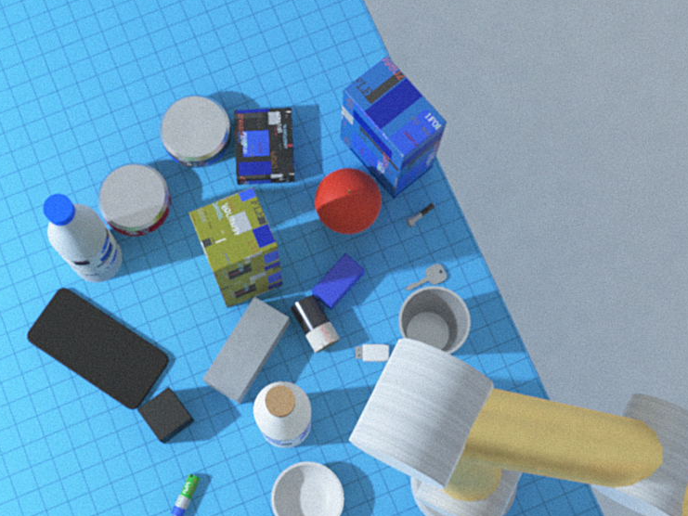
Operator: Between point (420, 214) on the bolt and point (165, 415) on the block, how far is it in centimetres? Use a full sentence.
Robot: The direct distance between point (165, 415) on the block and point (420, 214) on the bolt works out to 38.4 cm.
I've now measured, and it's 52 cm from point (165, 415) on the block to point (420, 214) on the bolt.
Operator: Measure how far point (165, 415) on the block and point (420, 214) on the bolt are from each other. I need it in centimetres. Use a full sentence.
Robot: As the crow flies, point (165, 415) on the block to point (420, 214) on the bolt is 52 cm.
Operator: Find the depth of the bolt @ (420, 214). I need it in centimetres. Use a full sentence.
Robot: The z-distance from the camera to the bolt @ (420, 214) is 196.9 cm.
